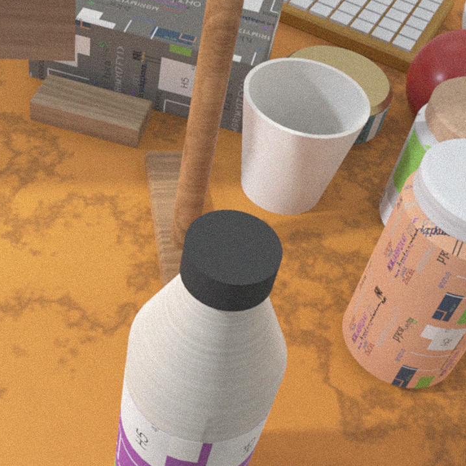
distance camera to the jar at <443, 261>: 334 millimeters
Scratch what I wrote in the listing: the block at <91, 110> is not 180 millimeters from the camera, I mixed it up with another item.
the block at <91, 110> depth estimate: 506 millimeters
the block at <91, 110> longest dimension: 80 millimeters
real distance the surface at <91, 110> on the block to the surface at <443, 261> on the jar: 269 millimeters
